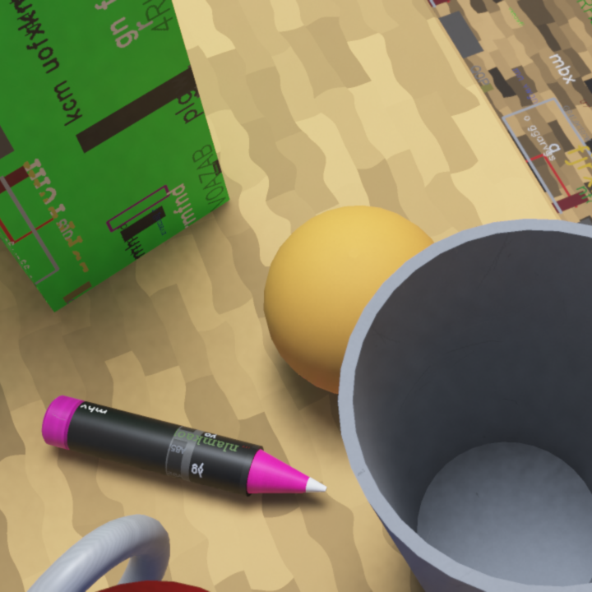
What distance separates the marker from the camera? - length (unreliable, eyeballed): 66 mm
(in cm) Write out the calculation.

Actual span: about 8.7 cm
Opposite edges: (43, 417), (325, 489)
Span in the image = sqrt((325 - 43)^2 + (489 - 417)^2) = 291 px
Focal length: about 1080 px
Distance from the camera = focal length * actual span / span in the image = 1080 * 8.7 / 291 = 32.3 cm
